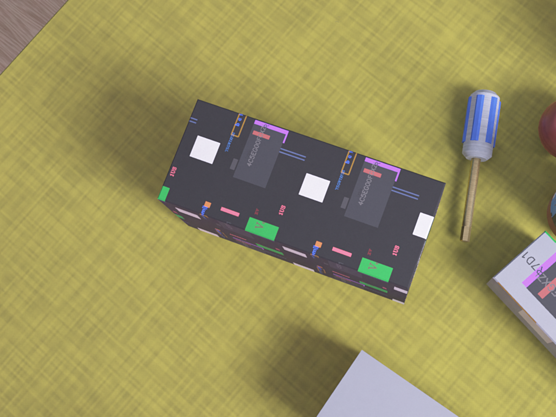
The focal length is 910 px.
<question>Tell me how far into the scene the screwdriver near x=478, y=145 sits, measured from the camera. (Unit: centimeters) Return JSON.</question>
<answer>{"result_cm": 61.3}</answer>
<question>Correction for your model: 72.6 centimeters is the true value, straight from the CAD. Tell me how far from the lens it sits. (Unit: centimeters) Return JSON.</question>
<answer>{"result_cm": 72.6}</answer>
